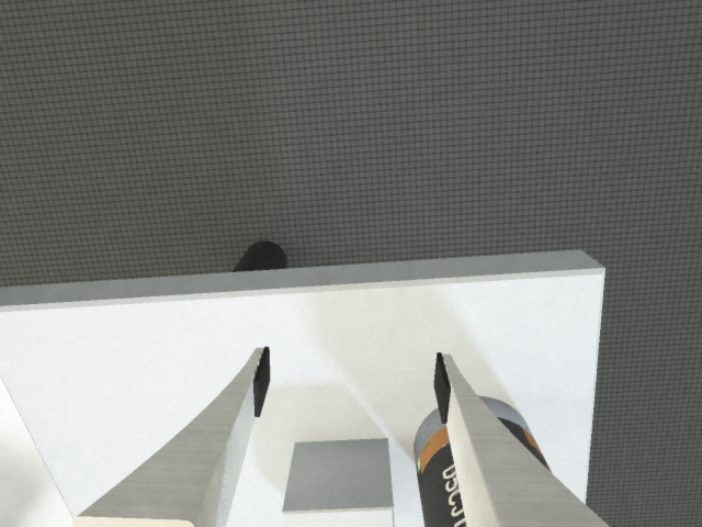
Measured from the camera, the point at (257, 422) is 23.8 cm away.
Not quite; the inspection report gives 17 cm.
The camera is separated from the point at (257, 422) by 17 cm.
